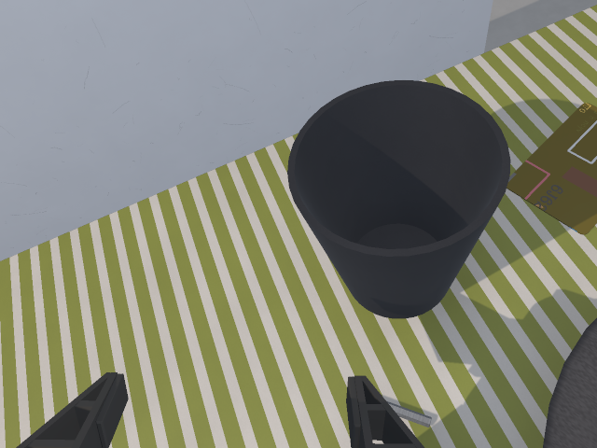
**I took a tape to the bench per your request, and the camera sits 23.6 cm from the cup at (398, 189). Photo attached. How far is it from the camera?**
23.6 cm.

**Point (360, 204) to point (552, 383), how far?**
11.4 cm.

